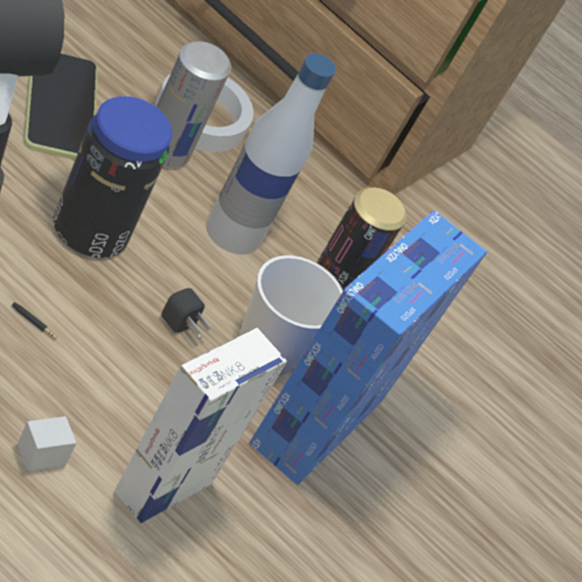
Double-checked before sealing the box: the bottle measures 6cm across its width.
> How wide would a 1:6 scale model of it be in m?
0.01 metres
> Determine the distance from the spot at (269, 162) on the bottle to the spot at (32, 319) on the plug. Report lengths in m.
about 0.27 metres
